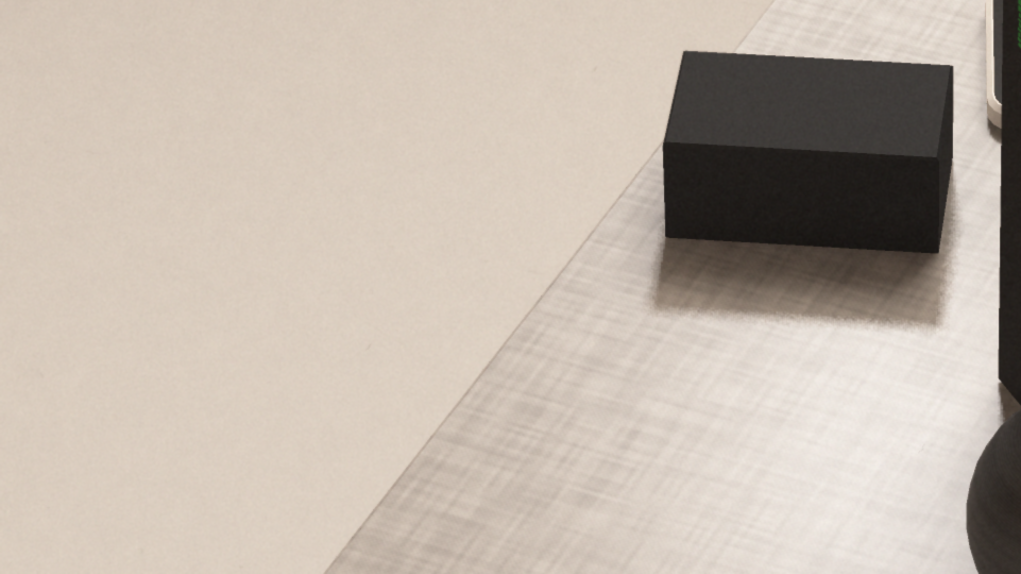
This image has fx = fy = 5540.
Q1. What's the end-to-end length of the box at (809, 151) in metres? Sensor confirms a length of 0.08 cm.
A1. That 0.08 cm doesn't fit this picture. I'd estimate 0.08 meters.

